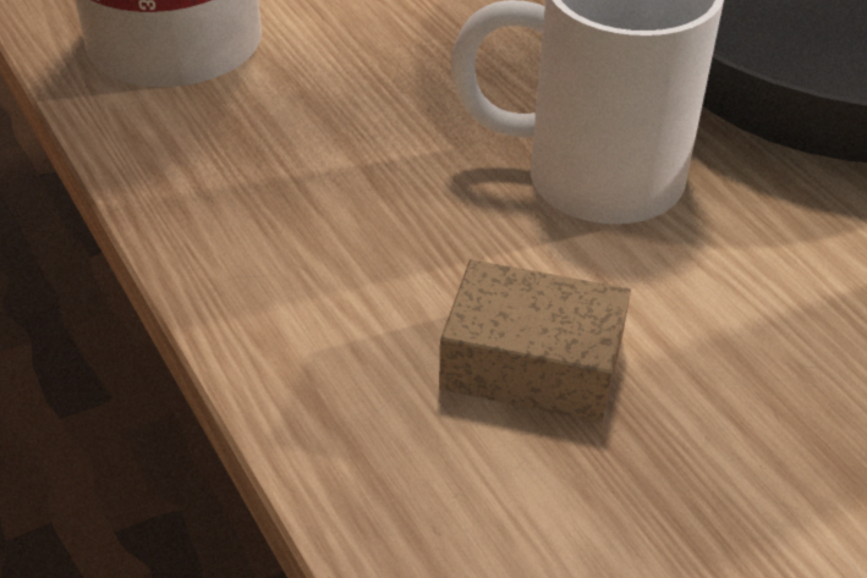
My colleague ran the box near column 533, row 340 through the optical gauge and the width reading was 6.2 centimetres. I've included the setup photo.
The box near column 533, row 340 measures 6.2 centimetres across.
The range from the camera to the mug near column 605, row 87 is 48 centimetres.
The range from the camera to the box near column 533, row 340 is 44.6 centimetres.
